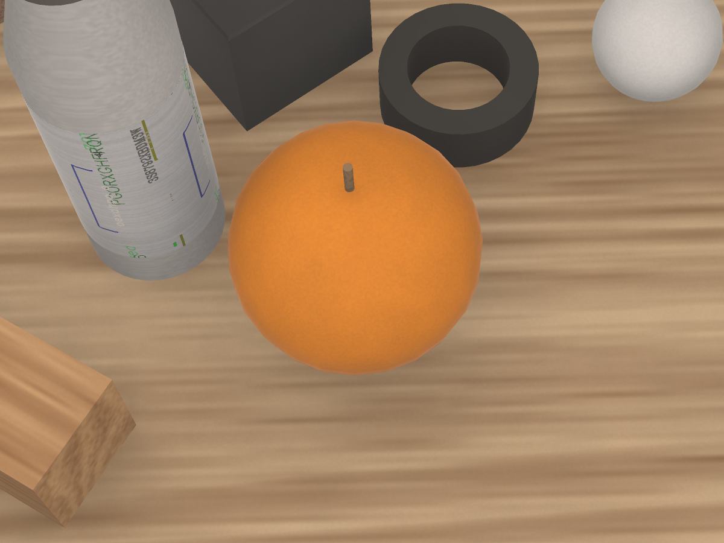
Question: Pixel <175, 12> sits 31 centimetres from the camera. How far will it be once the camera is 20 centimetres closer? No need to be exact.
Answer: 11 centimetres

